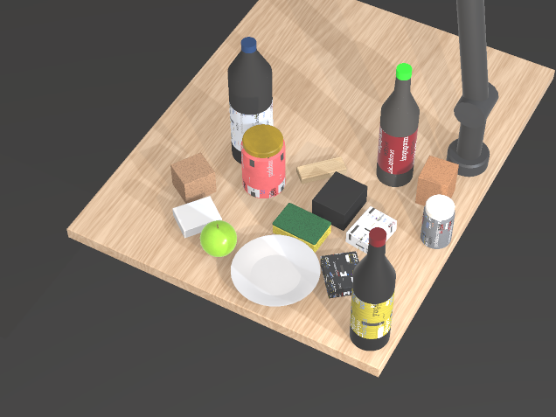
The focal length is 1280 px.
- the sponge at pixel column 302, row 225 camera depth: 2.53m.
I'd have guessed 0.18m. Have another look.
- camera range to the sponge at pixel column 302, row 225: 2.53m.
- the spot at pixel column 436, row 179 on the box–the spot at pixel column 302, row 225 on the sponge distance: 0.28m.
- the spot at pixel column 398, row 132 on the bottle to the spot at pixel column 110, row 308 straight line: 1.32m.
